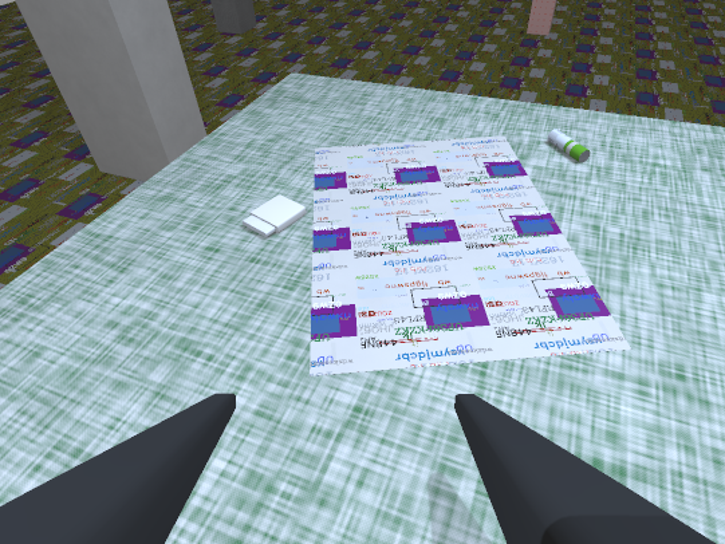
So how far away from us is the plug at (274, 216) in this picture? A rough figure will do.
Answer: About 16 inches
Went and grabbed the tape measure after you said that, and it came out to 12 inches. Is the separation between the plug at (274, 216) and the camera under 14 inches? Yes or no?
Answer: Yes
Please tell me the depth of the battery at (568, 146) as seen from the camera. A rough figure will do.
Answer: About 14 inches
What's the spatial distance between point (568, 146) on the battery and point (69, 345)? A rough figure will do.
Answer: About 14 inches
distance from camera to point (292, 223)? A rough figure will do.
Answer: About 12 inches
